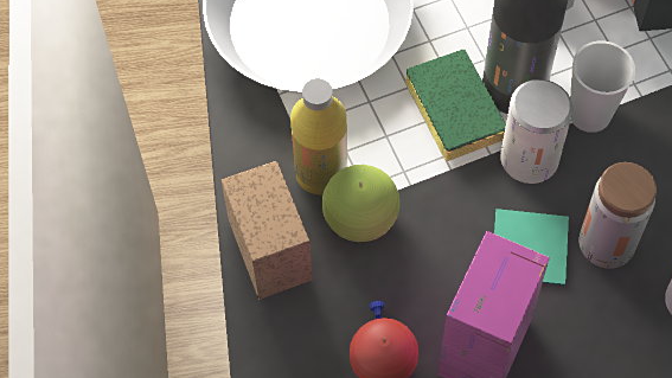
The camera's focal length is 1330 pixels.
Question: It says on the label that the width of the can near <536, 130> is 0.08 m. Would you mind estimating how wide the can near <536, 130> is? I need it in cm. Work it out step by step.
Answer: Physical span = 8.0 cm (given)
Answer: 8.0 cm
